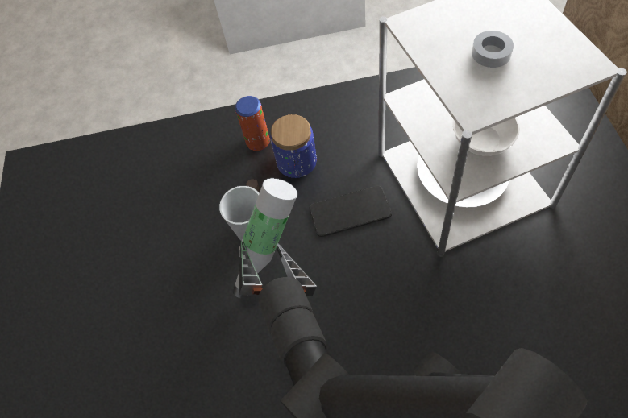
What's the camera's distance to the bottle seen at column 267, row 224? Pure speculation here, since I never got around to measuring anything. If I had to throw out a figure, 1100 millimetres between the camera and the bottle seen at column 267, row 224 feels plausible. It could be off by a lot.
About 961 millimetres from the camera.

